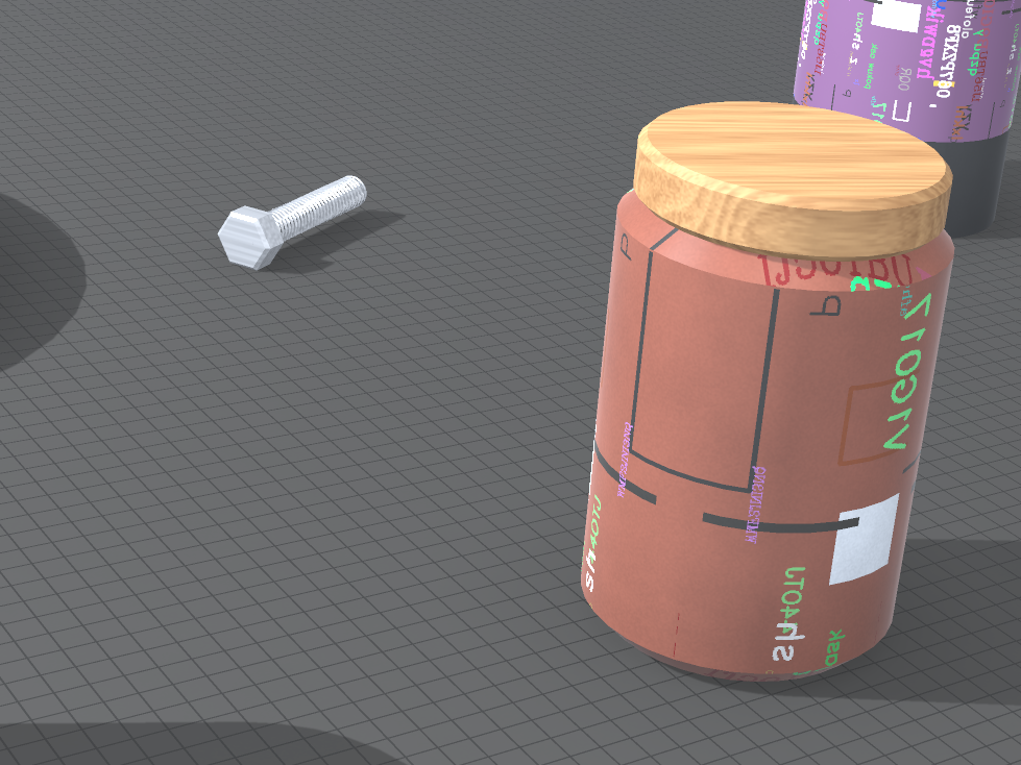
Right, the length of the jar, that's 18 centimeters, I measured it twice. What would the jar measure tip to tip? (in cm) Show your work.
Real span = 18.0 cm (as stated)
There's nothing to calculate: the length is 18.0 cm.
